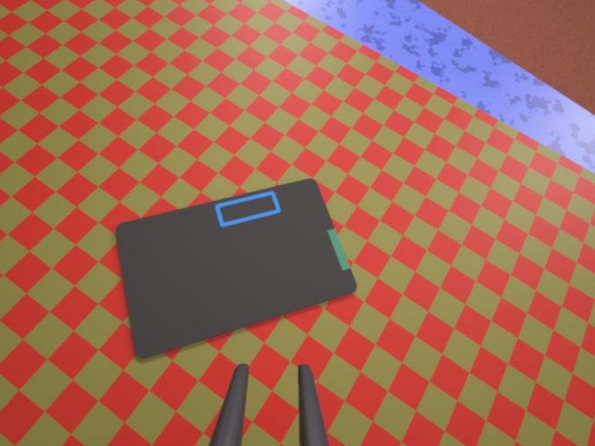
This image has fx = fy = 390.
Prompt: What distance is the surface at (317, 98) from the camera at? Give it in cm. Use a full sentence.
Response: The camera sees the surface at (317, 98) at a depth of 19.4 centimeters.

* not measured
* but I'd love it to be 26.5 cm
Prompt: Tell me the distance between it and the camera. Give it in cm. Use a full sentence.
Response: The camera sees the surface at (317, 98) at a depth of 19.4 centimeters.

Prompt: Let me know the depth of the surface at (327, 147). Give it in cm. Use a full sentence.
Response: Seen from the camera, the surface at (327, 147) lies at a depth of 18.3 centimeters.

